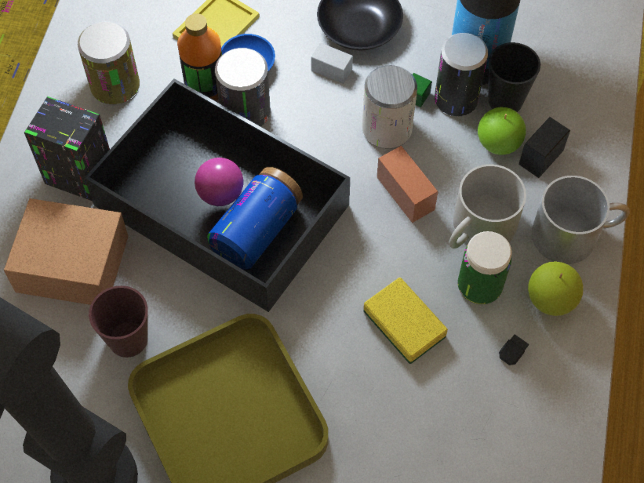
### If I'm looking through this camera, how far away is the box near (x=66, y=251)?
4.9 ft

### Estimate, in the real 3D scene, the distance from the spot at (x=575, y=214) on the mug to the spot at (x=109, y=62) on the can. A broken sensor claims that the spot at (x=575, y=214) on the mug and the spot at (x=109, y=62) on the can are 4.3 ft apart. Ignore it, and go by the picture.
2.3 ft

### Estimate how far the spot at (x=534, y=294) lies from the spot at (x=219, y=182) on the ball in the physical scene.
1.5 ft

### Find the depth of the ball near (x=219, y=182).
5 ft

